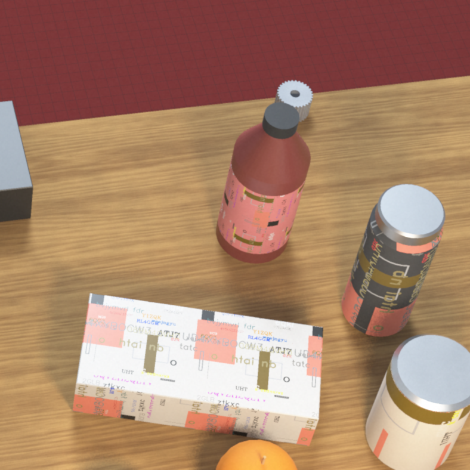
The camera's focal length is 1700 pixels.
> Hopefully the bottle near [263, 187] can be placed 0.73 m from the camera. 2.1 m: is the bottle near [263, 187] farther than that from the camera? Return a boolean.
false
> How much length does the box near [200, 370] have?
It's 0.2 m long.
